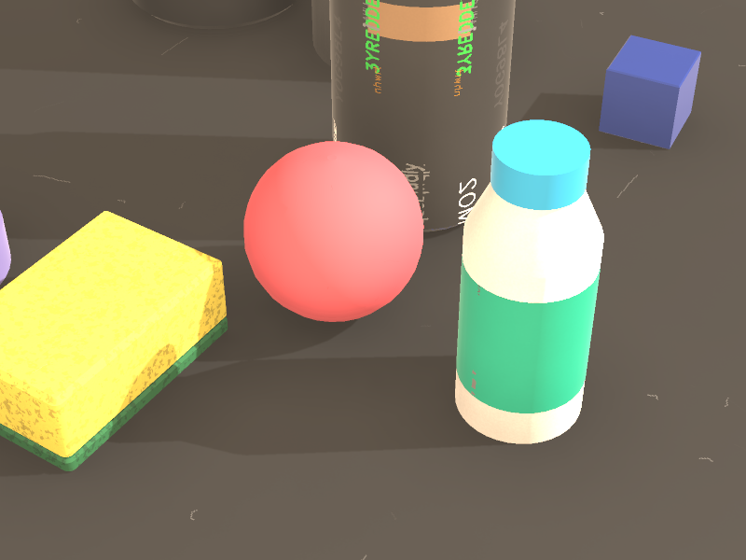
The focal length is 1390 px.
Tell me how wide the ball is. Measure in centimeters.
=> Looks like 6.5 centimeters.
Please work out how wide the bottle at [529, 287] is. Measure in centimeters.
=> Somewhere near 4.4 centimeters.
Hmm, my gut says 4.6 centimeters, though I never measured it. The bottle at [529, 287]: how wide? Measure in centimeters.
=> I'd say 4.4 centimeters.
